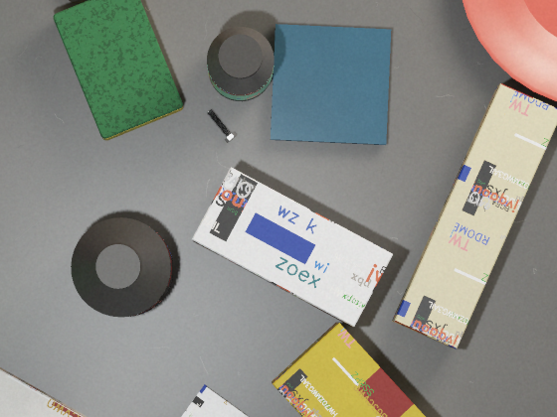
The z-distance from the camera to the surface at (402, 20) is 2.29 meters.
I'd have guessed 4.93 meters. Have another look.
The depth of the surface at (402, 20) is 2.29 meters.
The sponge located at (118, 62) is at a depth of 2.26 meters.
